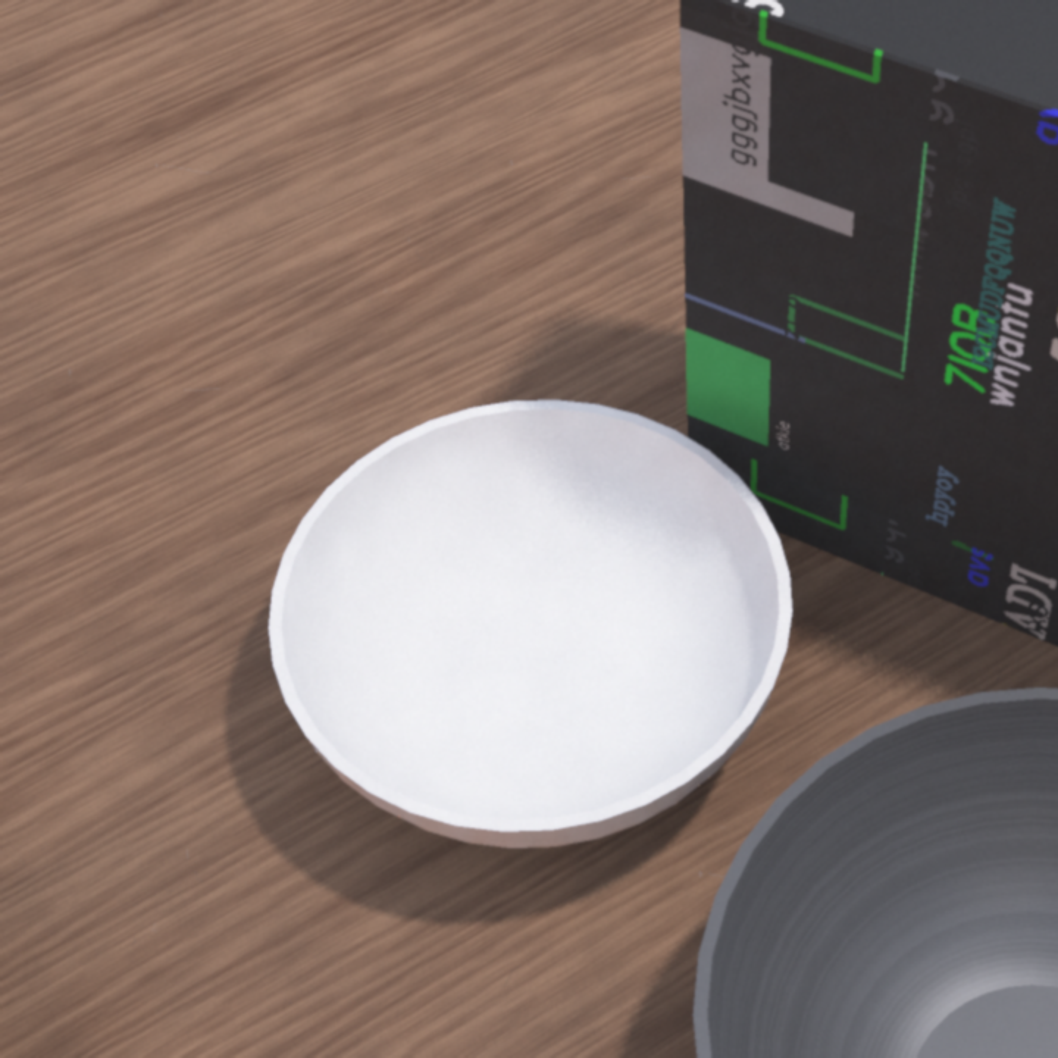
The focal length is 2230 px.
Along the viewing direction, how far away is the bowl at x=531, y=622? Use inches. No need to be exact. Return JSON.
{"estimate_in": 24}
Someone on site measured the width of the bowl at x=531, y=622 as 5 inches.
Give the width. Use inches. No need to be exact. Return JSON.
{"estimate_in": 5}
